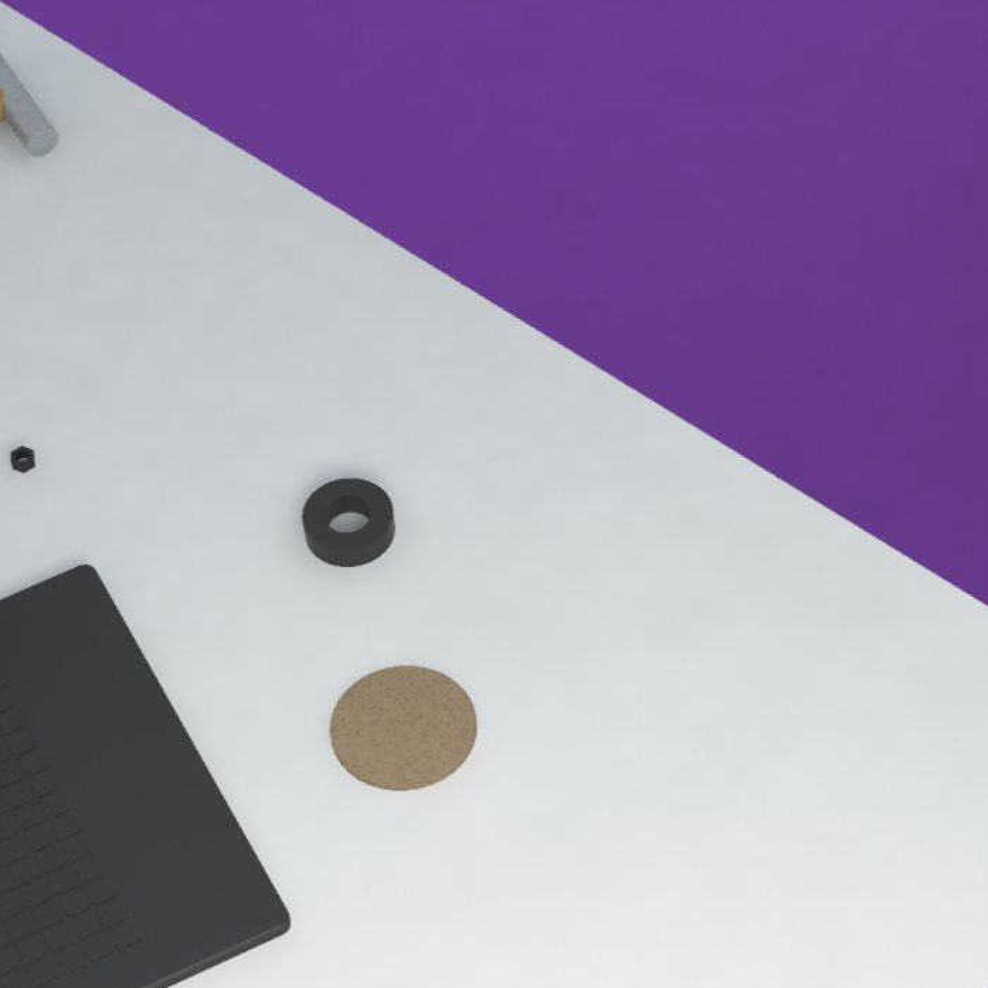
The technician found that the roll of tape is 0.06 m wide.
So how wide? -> 0.06 m.
